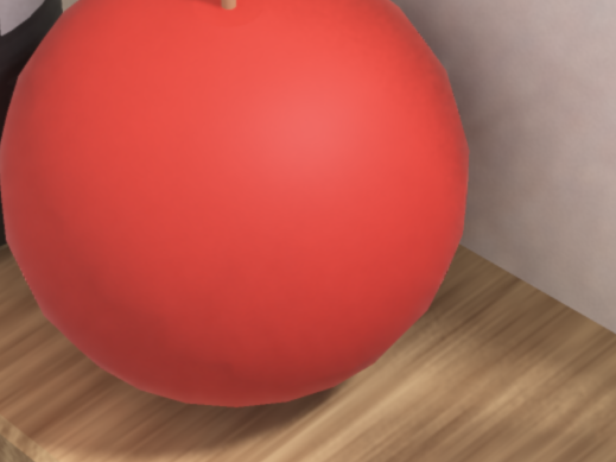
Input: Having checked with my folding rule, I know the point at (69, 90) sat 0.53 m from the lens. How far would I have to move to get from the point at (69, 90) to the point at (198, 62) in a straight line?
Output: ~0.026 m
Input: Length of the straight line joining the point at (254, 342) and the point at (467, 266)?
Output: ~0.088 m
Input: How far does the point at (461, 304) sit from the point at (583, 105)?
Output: ~0.06 m
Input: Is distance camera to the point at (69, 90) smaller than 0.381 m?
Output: Nope
